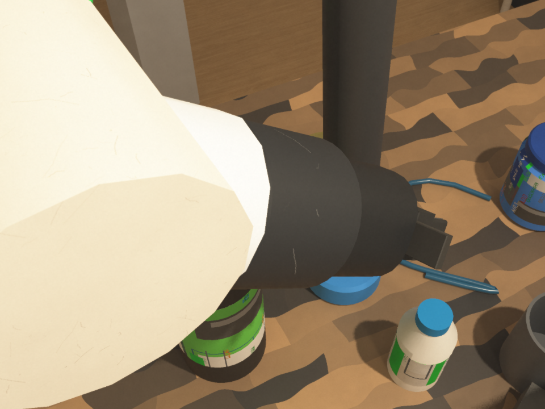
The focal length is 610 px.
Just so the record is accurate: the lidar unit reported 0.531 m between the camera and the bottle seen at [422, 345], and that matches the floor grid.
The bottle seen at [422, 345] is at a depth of 0.531 m.
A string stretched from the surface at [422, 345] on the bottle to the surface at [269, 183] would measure 0.349 m.
